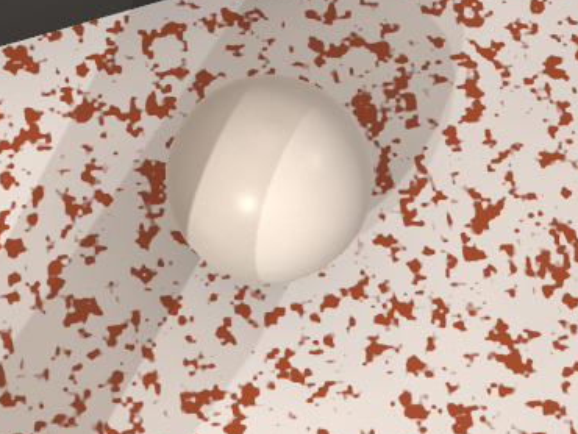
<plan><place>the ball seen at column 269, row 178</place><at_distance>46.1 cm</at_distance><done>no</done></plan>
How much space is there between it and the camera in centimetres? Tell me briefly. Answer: Measured from the camera, the ball seen at column 269, row 178 is 40.5 cm away.
